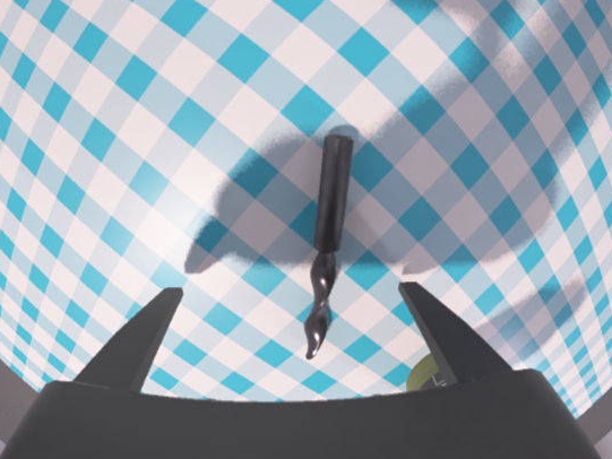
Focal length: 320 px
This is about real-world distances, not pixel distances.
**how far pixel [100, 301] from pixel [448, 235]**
approx 17.5 cm

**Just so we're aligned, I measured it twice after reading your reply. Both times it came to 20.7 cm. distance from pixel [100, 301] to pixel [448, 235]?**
According to the information above, 20.7 cm.

